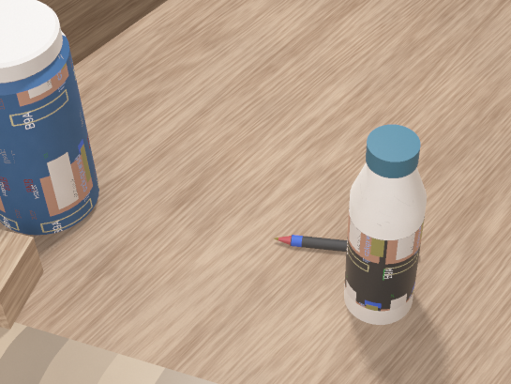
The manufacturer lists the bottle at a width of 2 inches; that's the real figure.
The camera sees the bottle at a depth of 26.9 inches.
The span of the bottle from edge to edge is 2 inches.
